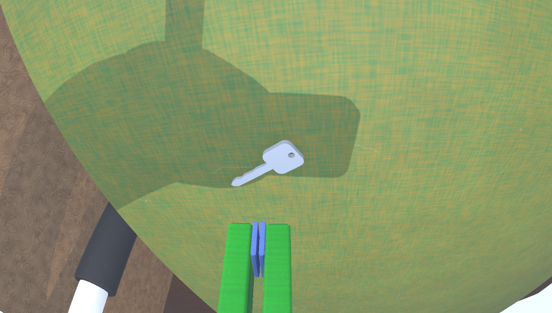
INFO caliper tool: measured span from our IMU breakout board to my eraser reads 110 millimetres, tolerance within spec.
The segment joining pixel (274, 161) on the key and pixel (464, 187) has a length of 144 millimetres.
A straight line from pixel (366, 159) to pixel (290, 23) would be 91 millimetres long.
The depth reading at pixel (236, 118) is 143 millimetres.
